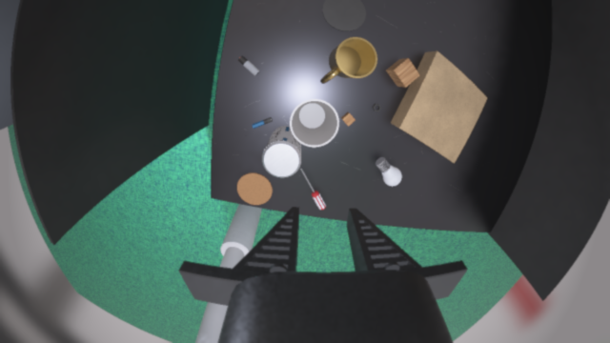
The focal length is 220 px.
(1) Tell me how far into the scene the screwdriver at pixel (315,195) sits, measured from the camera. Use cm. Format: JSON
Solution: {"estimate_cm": 50.7}
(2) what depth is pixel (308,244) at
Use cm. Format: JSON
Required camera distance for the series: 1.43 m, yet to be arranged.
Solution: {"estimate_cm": 152.2}
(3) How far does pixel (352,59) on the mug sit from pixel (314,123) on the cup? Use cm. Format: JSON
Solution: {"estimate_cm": 15.8}
